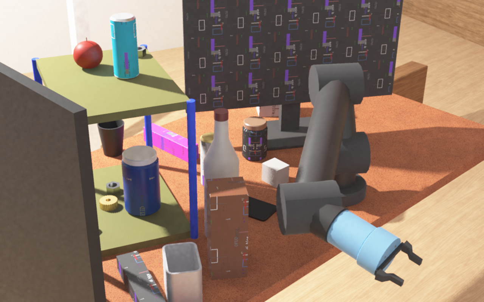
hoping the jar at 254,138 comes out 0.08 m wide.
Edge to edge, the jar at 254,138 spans 0.06 m.
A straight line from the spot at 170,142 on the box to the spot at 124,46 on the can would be 0.47 m long.
